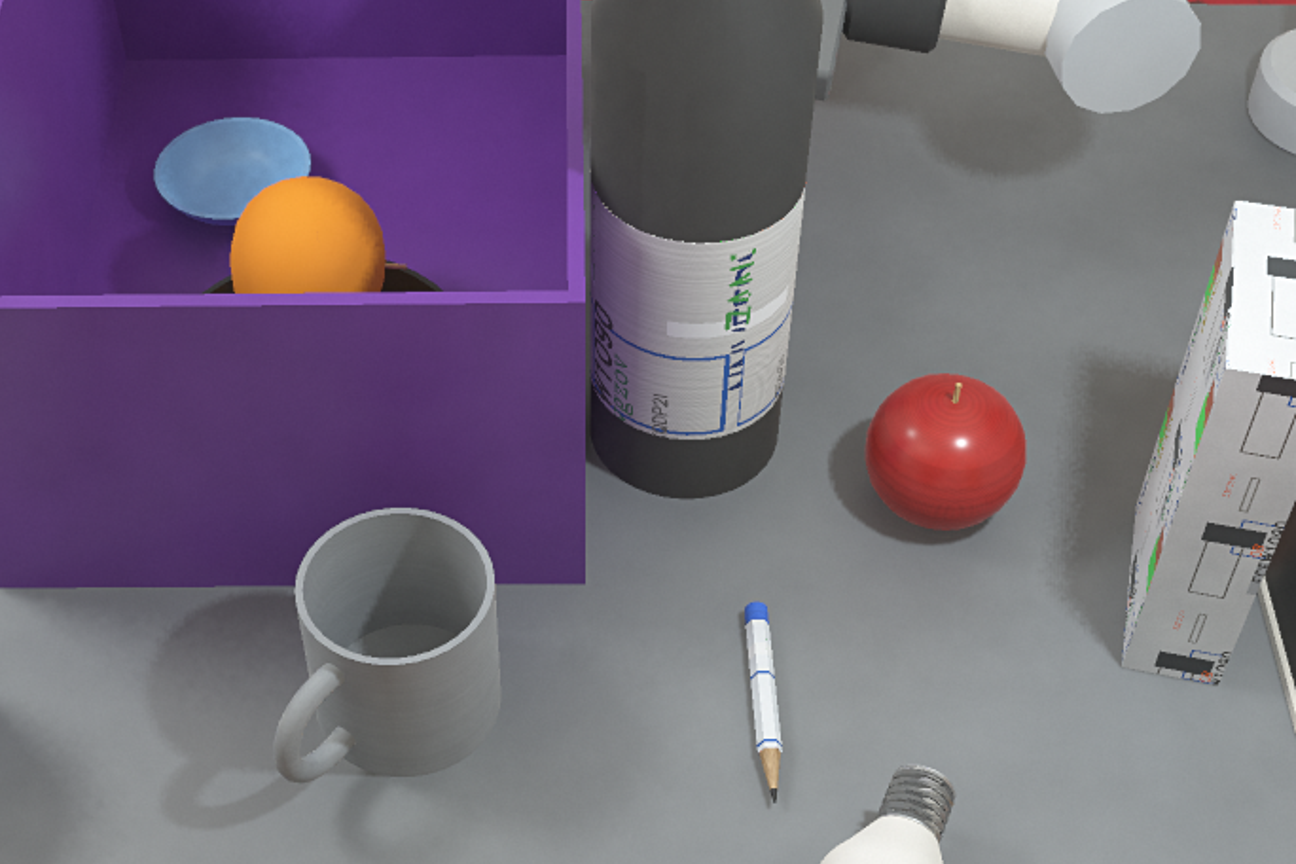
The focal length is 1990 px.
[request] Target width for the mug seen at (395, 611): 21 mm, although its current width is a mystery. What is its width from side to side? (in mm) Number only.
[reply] 75
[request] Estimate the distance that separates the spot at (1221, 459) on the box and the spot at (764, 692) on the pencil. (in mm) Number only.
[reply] 204
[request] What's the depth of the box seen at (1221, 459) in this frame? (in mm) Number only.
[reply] 735
